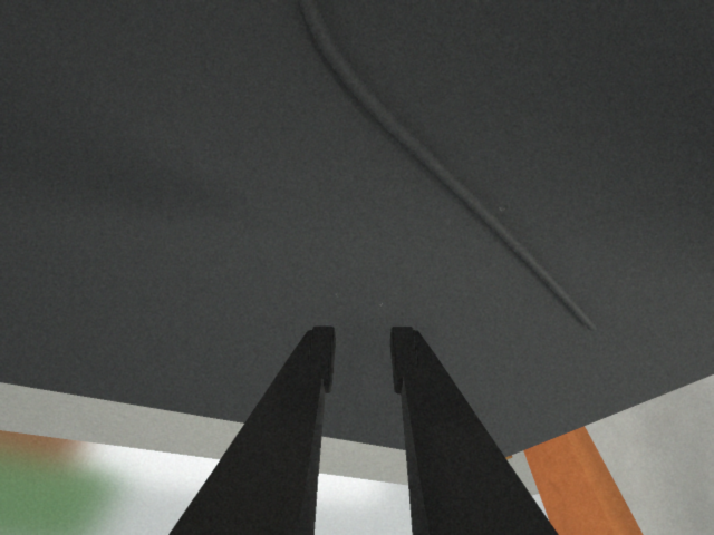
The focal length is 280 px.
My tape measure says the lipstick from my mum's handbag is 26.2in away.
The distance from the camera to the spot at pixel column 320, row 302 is 6.7in.
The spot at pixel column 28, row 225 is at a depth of 5.5in.
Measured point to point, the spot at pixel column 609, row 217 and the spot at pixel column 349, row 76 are 5.1in apart.
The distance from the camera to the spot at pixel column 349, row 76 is 3.6in.
